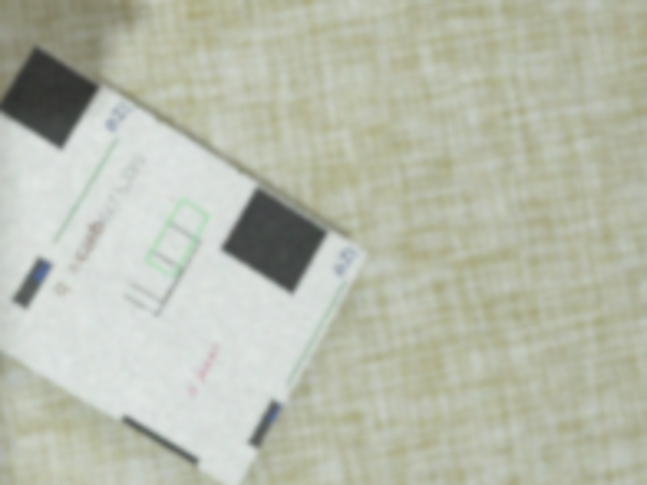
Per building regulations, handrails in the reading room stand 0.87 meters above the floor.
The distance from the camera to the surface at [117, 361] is 0.39 meters.
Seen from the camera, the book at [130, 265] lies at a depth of 0.392 meters.
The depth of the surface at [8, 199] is 0.371 meters.
